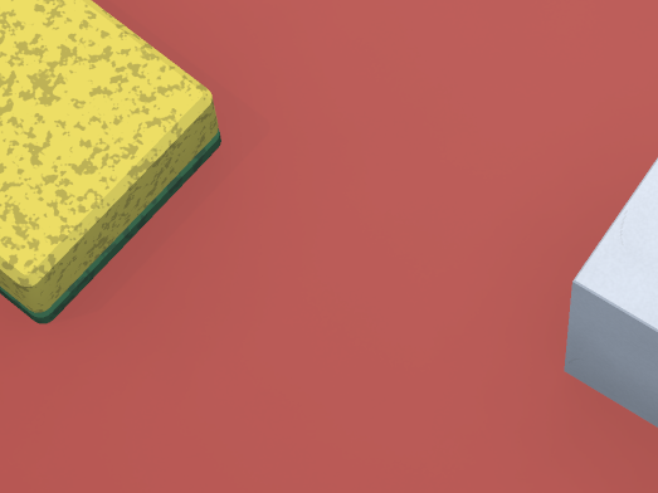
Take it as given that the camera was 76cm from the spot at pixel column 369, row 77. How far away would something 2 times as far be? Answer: 152cm.
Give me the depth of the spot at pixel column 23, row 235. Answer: 71cm.
